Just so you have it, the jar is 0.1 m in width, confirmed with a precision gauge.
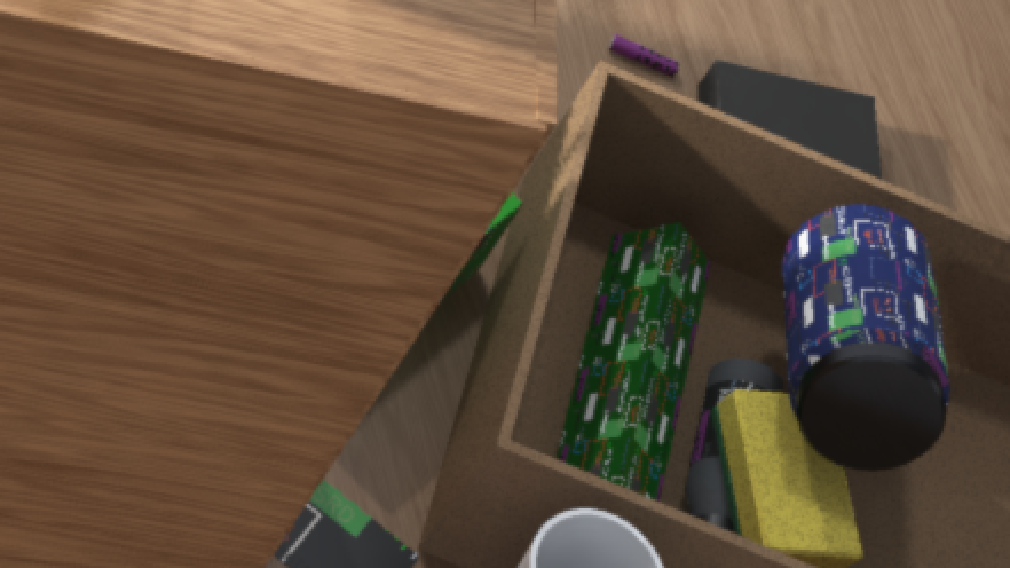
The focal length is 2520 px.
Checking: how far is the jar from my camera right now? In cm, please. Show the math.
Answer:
Physical span = 10.0 cm (from the question)
Edge pixels: (786, 343), (941, 334)
Span in the image = sqrt((941 - 786)^2 + (343 - 334)^2) = 155 px
Depth = focal length * physical span / span in the image = 2520 * 10.0 / 155 = 162.6 cm
